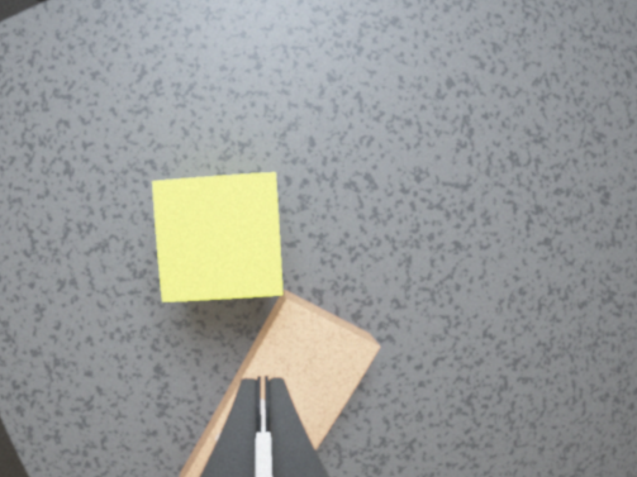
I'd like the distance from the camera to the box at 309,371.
25.5 cm

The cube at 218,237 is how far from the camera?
21.4 cm

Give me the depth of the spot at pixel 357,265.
28.2 cm

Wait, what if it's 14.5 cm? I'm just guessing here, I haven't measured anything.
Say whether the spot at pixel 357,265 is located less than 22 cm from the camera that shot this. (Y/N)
N

